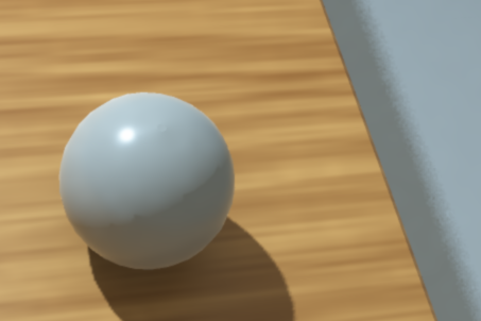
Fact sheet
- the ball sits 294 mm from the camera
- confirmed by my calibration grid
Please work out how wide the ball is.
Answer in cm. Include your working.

Distance from the camera = 29.4 cm (from the question)
Edge pixels: (85, 118), (209, 242)
Span in pixels = √((209 − 85)² + (242 − 118)²) = 175 px
Focal length ≈ 1240 px
Physical span = distance from the camera × span in pixels / focal length = 29.4 × 175 / 1240 = 4.1 cm
